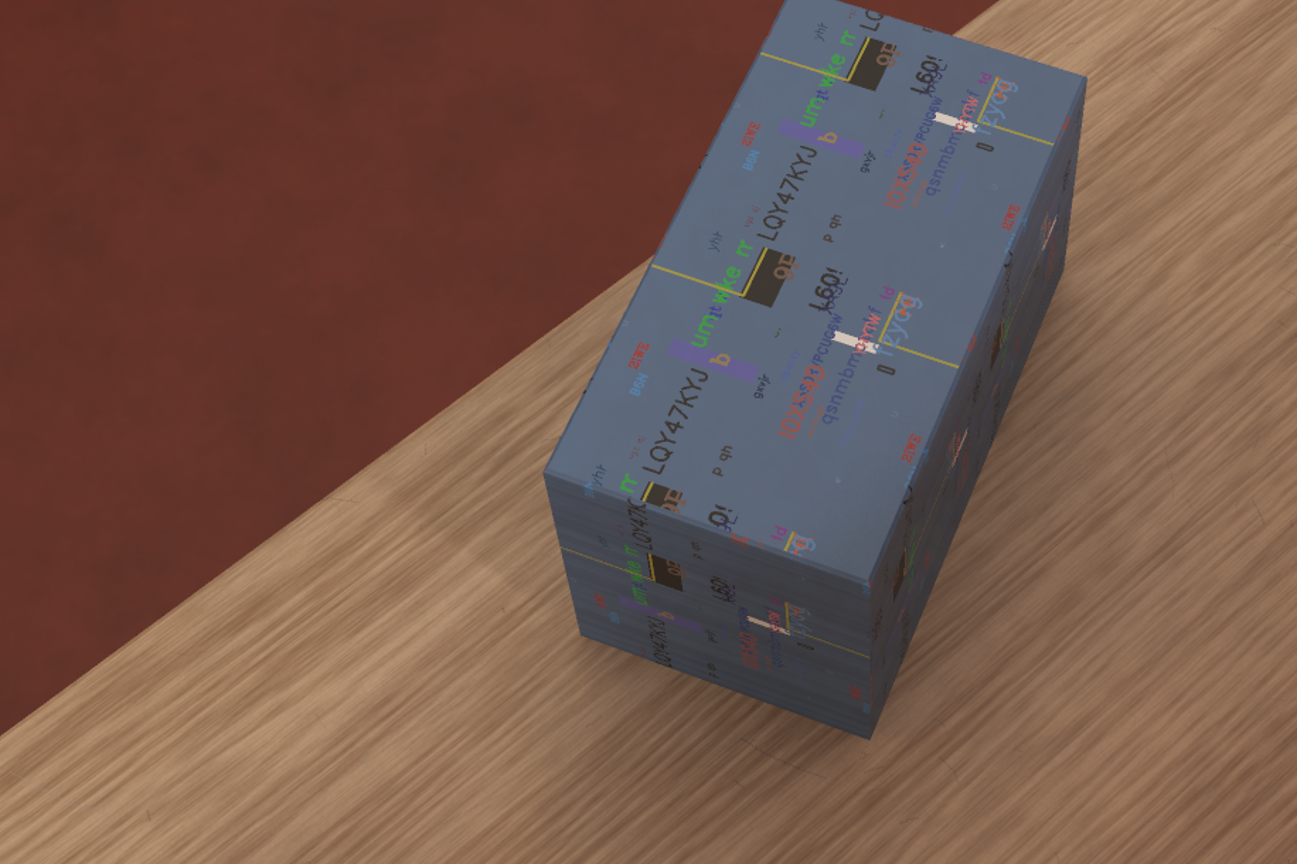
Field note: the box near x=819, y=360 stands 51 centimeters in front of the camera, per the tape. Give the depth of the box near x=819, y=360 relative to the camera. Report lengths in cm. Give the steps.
Depth = 51.0 cm (your figure)
No estimate is needed, so the answer is 51.0 cm.
